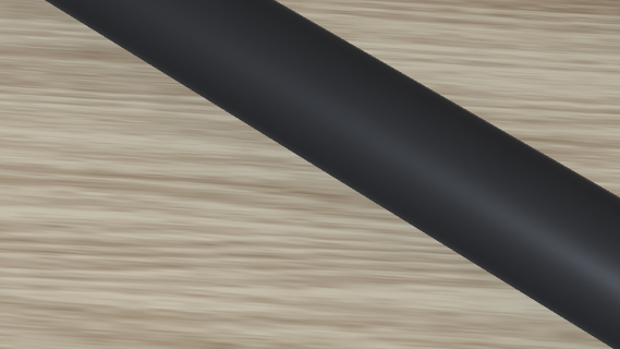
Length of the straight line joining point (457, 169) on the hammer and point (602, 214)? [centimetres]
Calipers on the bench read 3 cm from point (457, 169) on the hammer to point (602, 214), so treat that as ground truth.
3cm
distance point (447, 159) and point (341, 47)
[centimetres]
about 3.6cm
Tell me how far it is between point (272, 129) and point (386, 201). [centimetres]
about 3cm
